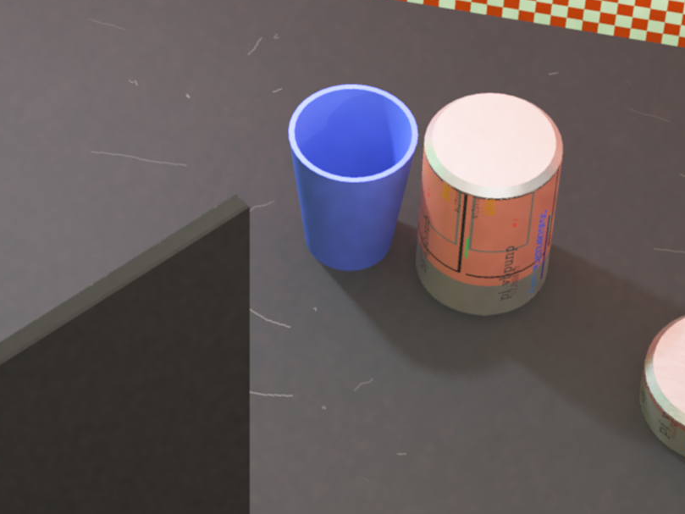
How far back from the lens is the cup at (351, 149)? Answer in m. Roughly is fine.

It's 1.6 metres away.

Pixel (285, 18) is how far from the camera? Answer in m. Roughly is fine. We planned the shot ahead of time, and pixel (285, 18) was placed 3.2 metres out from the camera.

3.2 metres.

